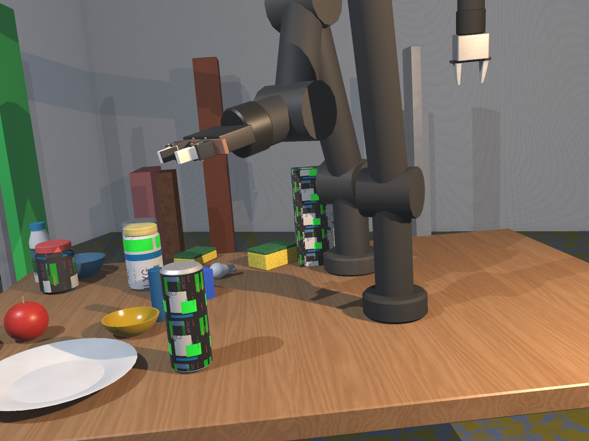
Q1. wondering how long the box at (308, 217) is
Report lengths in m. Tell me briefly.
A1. My estimate is 0.203 m.

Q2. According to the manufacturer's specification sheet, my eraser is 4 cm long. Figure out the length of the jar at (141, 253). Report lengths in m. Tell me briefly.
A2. Roughly 0.128 m.

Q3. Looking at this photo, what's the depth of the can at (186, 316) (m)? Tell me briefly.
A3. Roughly 0.679 m.

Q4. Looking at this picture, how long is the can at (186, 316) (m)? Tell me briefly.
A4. Looks like 0.139 m.

